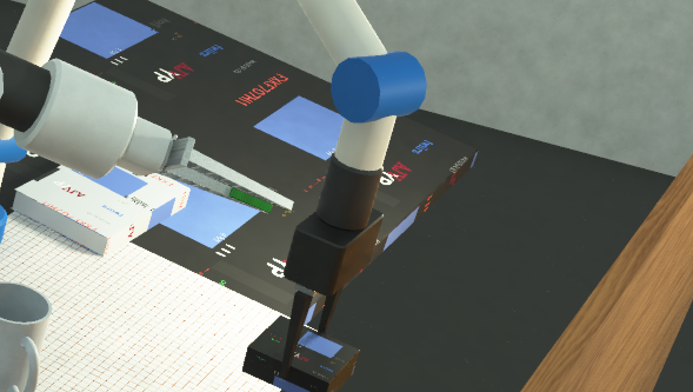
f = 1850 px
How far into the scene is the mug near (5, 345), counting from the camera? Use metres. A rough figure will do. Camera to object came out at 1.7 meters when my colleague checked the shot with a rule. 1.7 meters
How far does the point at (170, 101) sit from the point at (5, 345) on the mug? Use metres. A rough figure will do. 0.8 meters
